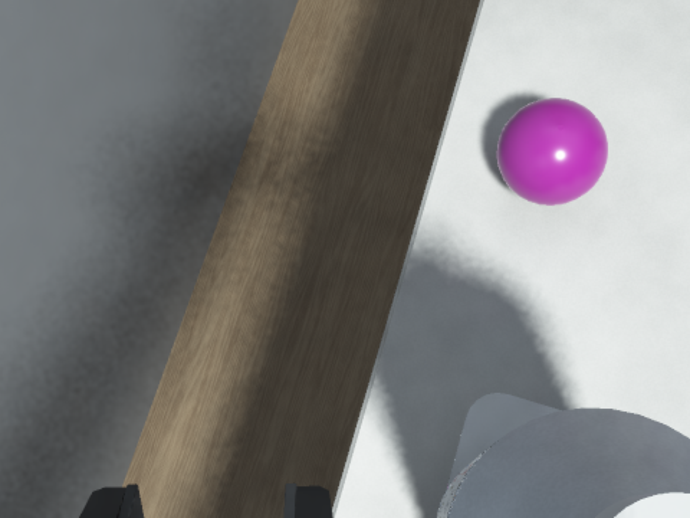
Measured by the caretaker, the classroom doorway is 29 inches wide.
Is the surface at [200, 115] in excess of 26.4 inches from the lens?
Yes.
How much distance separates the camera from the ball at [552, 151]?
About 11.6 inches.
